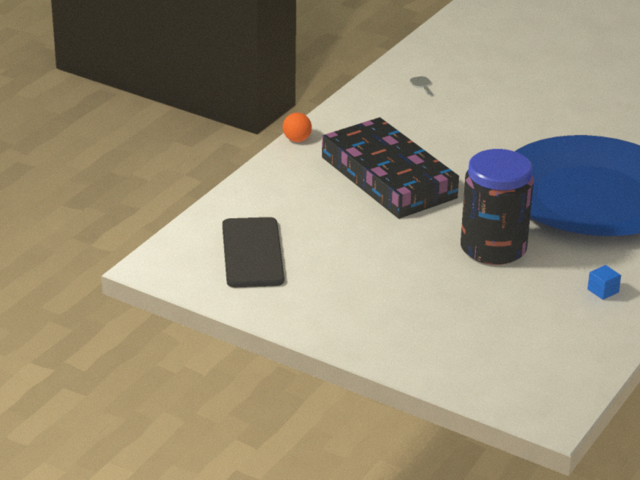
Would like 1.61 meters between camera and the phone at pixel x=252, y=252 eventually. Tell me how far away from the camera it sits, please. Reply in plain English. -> It's 2.17 meters away.
